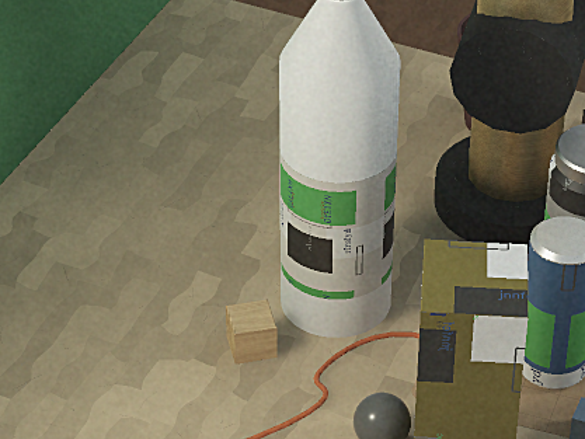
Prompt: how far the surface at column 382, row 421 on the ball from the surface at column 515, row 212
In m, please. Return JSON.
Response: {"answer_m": 0.27}

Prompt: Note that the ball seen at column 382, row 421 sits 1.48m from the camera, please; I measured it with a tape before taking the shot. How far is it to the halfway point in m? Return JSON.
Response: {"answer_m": 0.74}

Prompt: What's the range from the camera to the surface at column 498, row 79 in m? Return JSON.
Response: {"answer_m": 1.58}

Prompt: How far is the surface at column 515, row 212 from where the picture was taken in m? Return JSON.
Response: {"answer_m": 1.67}

